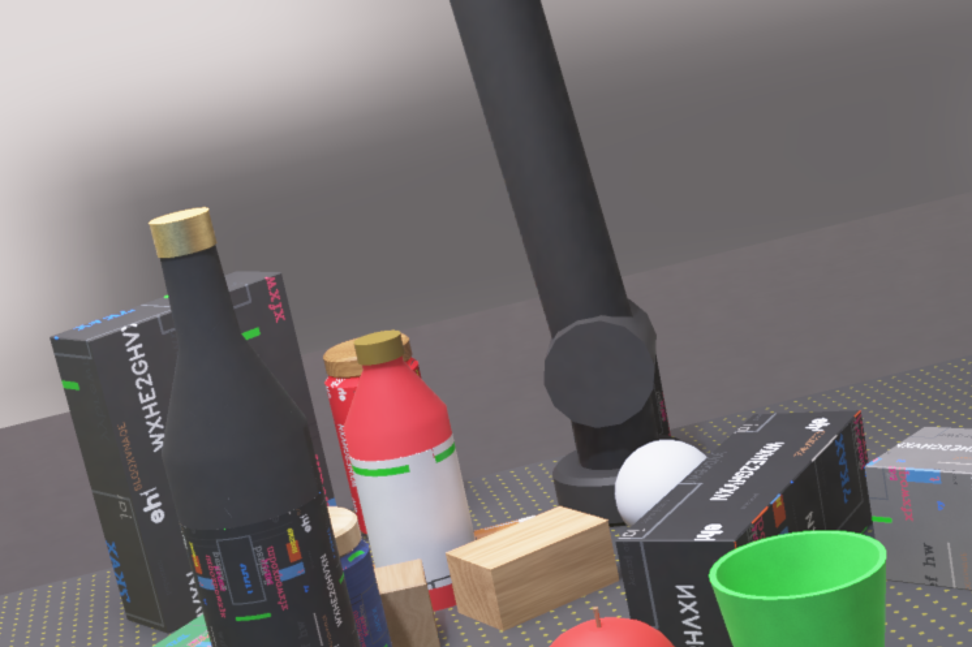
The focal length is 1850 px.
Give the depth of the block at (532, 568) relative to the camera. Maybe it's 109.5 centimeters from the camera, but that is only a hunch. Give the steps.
Physical size: about 5.8 cm
Edges: (516, 525), (550, 609)
Size in the image = sqrt((550 - 516)^2 + (609 - 525)^2) = 91 px
Distance = focal length * physical size / size in the image = 1850 * 5.8 / 91 = 117.9 cm
